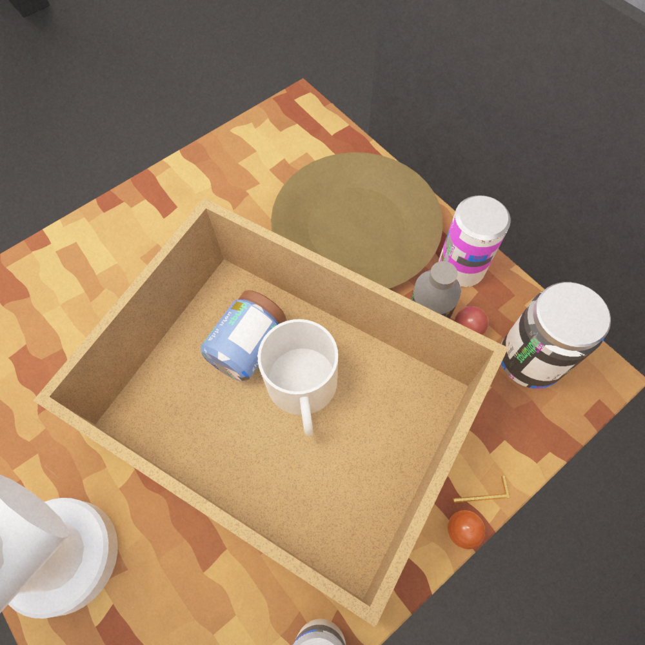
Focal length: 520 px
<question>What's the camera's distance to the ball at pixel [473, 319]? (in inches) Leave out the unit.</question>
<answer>25.9</answer>
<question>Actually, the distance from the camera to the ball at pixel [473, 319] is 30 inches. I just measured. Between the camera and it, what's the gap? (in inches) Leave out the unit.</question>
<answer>30</answer>
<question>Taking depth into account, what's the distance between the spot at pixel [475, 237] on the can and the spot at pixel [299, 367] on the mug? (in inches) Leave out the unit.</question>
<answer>12.2</answer>
